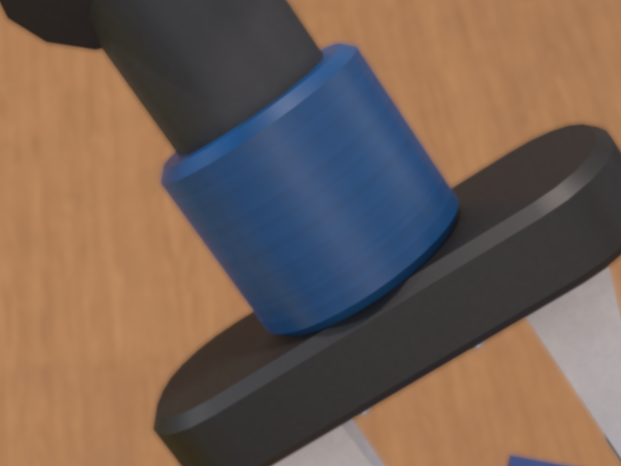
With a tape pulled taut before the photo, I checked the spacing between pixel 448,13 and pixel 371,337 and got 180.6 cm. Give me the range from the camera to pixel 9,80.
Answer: ~189.2 cm
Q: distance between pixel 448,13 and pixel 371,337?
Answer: 180.6 cm
